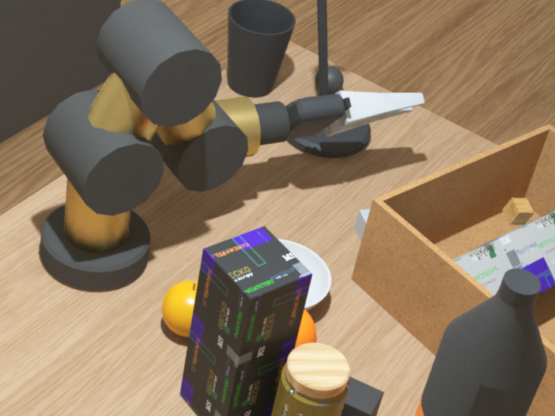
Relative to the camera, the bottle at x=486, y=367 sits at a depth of 960 millimetres.
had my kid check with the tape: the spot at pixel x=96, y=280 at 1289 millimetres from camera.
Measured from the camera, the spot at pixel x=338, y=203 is 1486 millimetres away.
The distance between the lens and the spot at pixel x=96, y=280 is 1289 millimetres.
